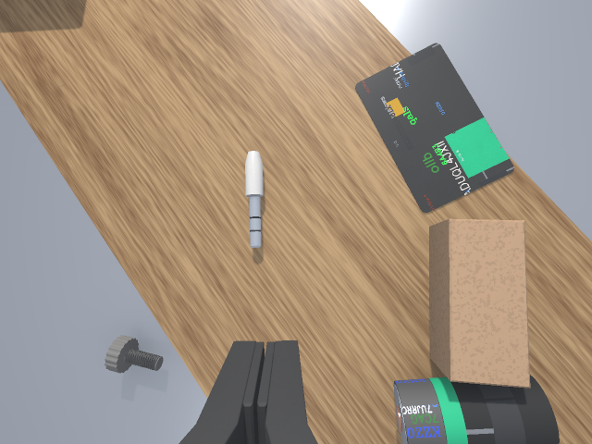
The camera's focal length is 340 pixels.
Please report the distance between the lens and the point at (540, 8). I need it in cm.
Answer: 19.2 cm
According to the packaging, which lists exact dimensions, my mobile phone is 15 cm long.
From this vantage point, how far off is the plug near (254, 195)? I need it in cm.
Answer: 19.5 cm
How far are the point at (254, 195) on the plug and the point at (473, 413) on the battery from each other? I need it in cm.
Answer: 14.7 cm
